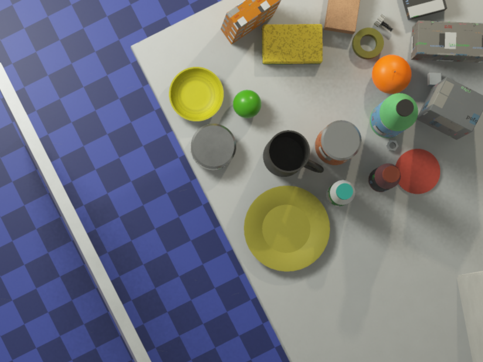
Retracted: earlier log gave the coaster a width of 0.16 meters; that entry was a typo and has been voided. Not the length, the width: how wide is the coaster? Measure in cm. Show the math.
Depth ≈ 351.4 cm
Endpoints: (401, 173), (439, 167)
Span in pixels = √((439 − 401)² + (173 − 167)²) = 38 px
Focal length ≈ 1870 px
Real span = depth × span in pixels ÷ focal length = 351.4 × 38 ÷ 1870 = 7.1 cm
